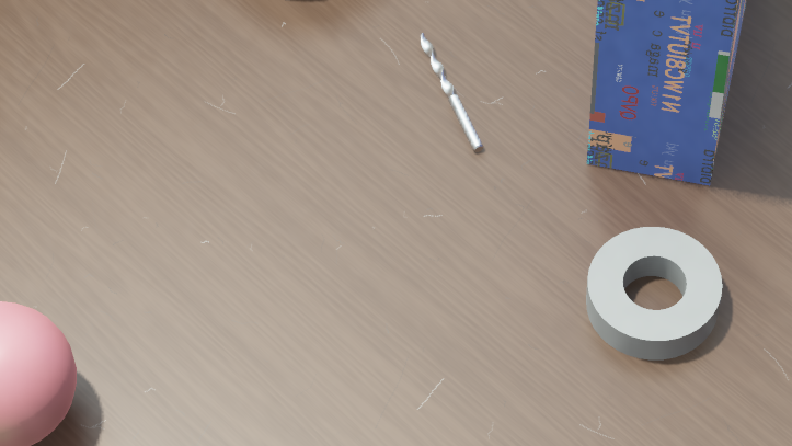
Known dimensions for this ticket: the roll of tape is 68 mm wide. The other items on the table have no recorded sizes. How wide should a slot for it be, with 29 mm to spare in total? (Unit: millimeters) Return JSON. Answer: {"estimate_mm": 97}
